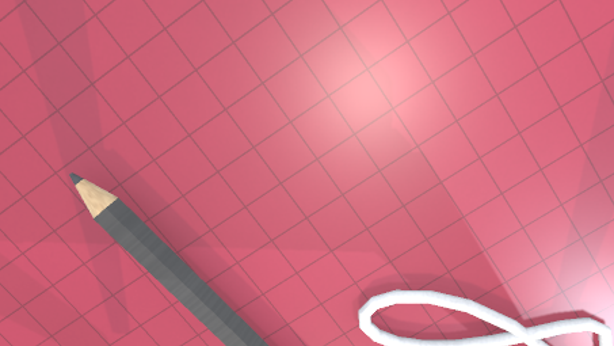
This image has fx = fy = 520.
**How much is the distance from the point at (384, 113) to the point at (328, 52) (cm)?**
1.7

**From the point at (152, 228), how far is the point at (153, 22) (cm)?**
4.6

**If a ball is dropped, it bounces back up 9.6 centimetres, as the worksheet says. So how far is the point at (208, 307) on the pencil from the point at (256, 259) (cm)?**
1.5

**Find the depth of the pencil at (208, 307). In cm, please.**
12

